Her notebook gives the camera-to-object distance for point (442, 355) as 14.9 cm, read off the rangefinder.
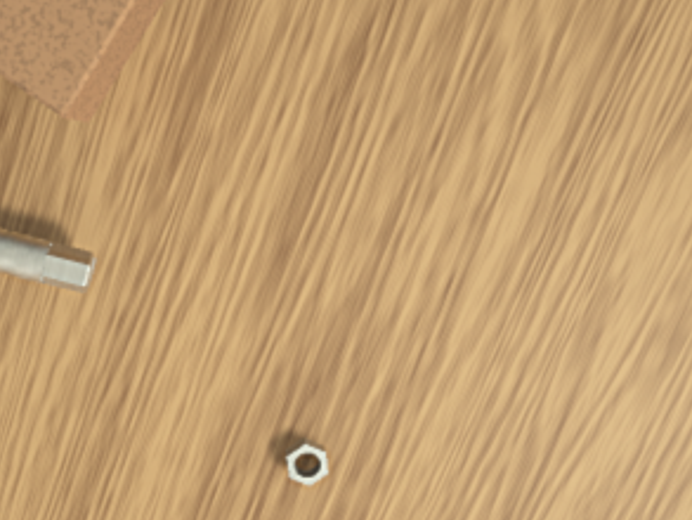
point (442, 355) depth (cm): 14.9
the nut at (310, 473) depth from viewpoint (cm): 14.6
